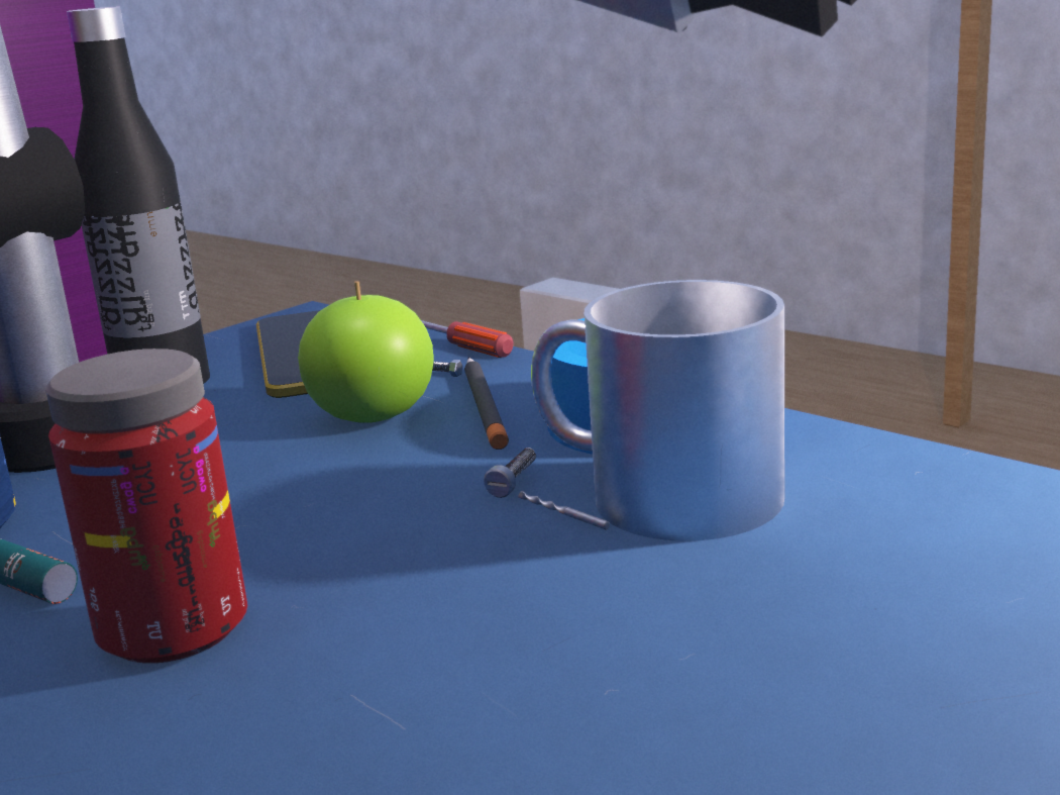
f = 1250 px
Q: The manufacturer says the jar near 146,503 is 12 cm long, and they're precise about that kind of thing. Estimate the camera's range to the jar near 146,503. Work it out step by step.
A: Physical size = 12.0 cm (from the question)
Edge pixels: (117, 353), (178, 659)
Apparent size = √((178 − 117)² + (659 − 353)²) = 312 px
Distance from the camera = focal length × physical size ÷ apparent size = 1250 × 12.0 ÷ 312 = 48.1 cm
